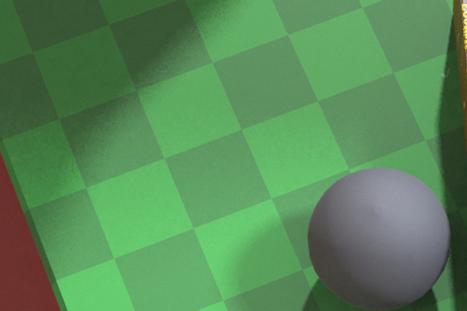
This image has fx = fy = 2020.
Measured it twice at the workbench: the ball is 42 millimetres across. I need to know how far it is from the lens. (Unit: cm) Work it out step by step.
True size ≈ 4.2 cm (given)
Edges: (328, 289), (429, 188)
Apparent size = √((429 − 328)² + (289 − 188)²) = 143 px
Distance = focal length × true size / apparent size = 2020 × 4.2 / 143 = 59.3 cm
